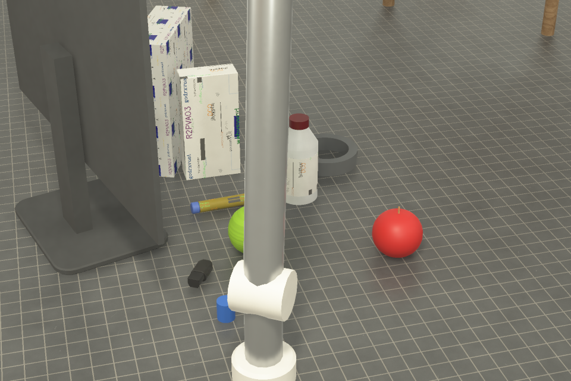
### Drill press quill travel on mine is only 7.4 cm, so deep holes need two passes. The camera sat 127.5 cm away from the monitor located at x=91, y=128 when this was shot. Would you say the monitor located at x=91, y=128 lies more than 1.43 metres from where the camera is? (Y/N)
N.

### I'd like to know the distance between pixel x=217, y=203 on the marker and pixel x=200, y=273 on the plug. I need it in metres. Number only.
0.185

